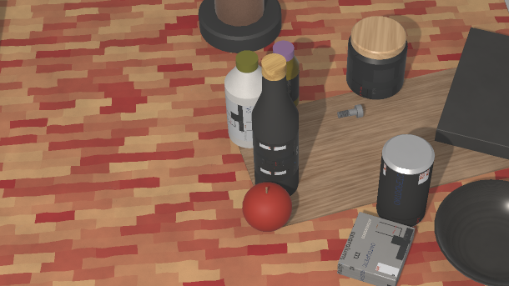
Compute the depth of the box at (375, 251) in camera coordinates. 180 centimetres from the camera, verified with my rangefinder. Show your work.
Distance = 180.0 cm (from the question)
So the depth is 180.0 cm.
